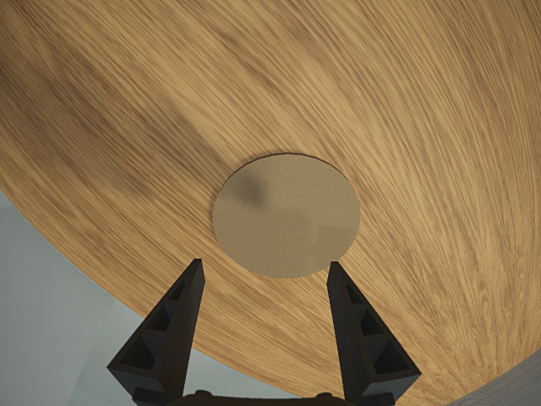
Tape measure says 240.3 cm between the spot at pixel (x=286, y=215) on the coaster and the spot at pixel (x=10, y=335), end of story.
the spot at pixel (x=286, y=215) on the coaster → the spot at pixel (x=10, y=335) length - 240.3 cm
